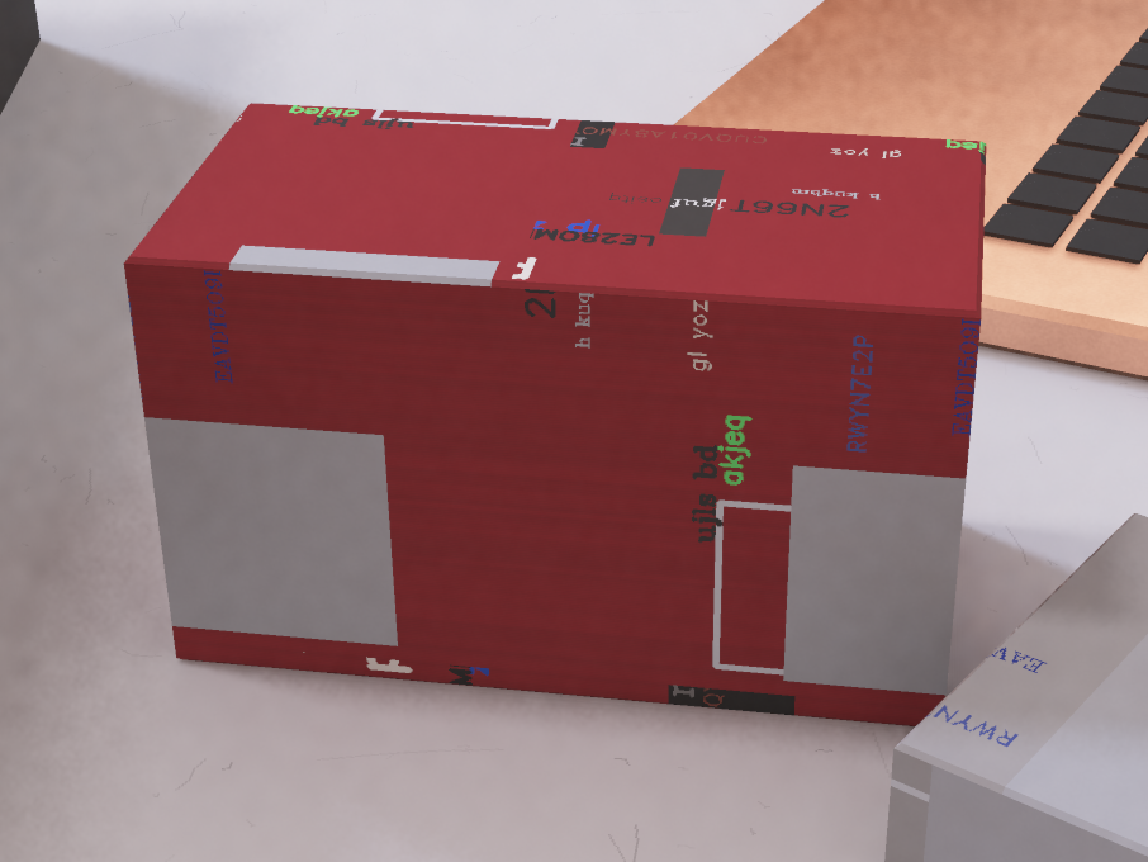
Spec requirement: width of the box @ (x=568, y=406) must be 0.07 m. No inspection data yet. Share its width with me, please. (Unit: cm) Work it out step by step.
Depth ≈ 33.3 cm
Opposite edges: (140, 391), (969, 434)
Apparent size = sqrt((969 - 140)^2 + (434 - 391)^2) = 830 px
Focal length ≈ 2210 px
Real size = depth * apparent size / focal length = 33.3 * 830 / 2210 = 12.5 cm
